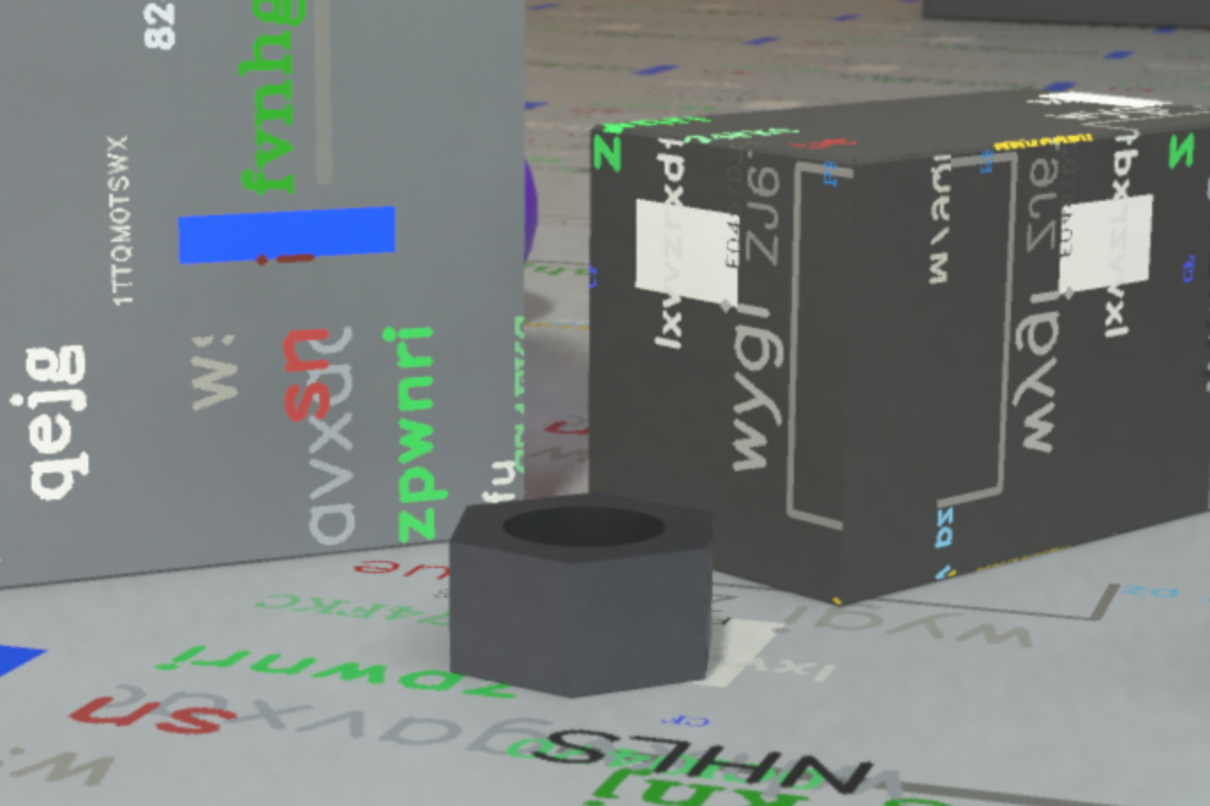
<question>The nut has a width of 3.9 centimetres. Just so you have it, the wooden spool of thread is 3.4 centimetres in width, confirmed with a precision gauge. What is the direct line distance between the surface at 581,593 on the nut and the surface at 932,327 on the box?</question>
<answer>8.9 centimetres</answer>
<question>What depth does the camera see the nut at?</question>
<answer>40.8 centimetres</answer>
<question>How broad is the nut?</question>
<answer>3.9 centimetres</answer>
